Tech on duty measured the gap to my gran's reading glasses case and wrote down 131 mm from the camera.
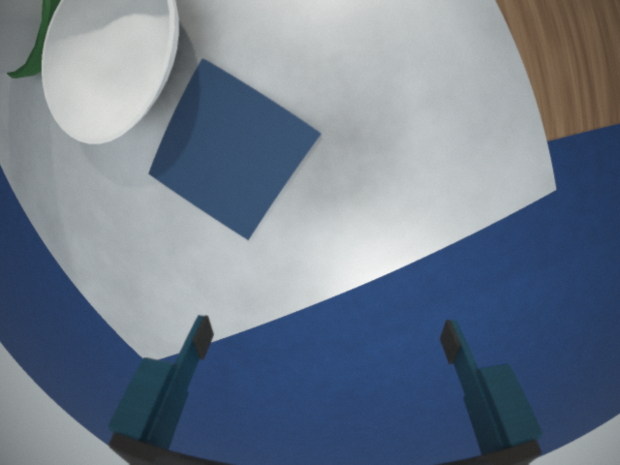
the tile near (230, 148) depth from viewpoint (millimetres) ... 172
